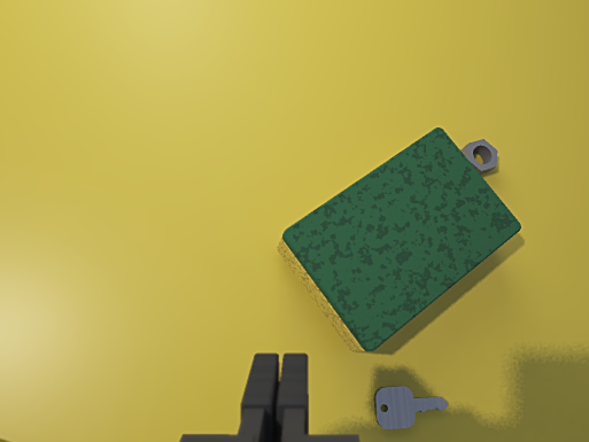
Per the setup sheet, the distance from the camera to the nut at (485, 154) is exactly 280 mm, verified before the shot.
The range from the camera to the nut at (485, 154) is 280 mm.
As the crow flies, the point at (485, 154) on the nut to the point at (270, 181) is 136 mm.
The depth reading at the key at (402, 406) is 230 mm.
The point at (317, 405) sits 228 mm from the camera.
